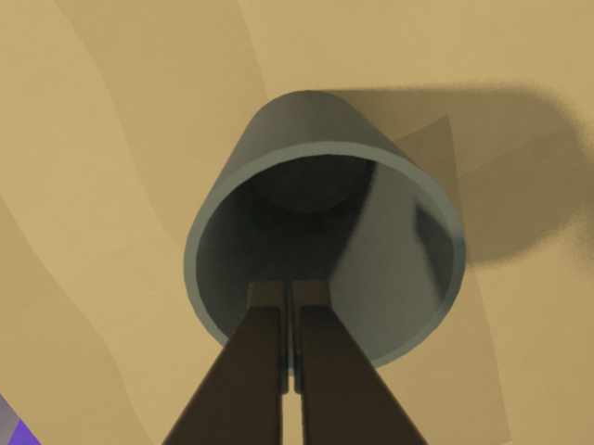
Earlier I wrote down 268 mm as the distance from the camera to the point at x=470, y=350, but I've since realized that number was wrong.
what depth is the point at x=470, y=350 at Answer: 260 mm.
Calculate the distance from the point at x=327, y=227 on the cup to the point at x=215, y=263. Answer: 60 mm.
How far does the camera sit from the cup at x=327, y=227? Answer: 210 mm.
